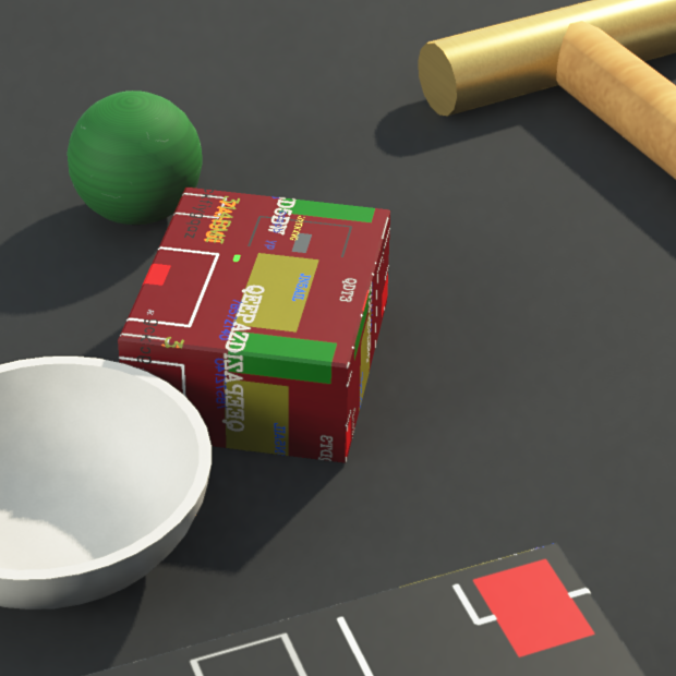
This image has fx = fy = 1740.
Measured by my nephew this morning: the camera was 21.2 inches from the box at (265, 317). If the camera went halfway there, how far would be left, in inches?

Going by the figure you gave, it's 10.6 inches.

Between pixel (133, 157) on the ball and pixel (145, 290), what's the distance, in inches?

Straight line: 3.2 inches.

